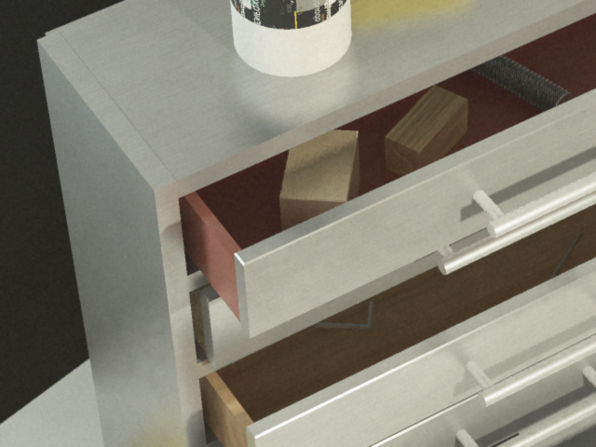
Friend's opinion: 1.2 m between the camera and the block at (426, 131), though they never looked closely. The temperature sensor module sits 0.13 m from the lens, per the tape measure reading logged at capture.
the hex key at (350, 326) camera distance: 1.69 m
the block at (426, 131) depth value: 1.53 m
